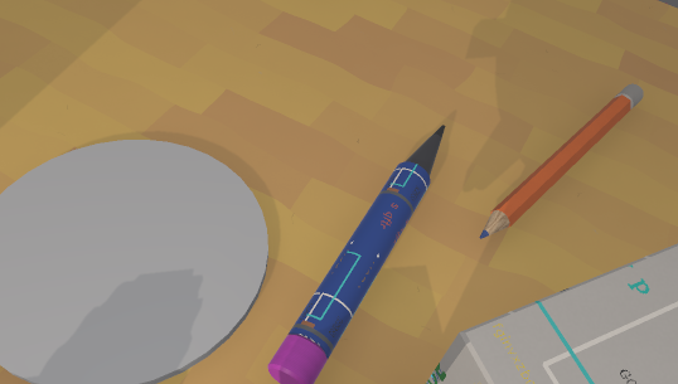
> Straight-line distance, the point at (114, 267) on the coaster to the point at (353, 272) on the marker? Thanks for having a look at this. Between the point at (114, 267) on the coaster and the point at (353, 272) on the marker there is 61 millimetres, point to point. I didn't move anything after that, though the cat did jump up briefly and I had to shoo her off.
61 millimetres
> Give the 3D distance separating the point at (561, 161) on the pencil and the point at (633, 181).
29 millimetres
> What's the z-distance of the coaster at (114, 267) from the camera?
145 millimetres
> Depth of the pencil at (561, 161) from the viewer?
175 millimetres
